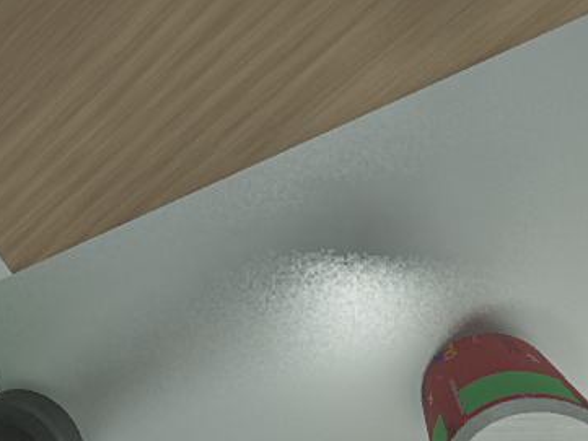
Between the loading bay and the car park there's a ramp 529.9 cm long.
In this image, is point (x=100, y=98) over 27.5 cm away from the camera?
yep

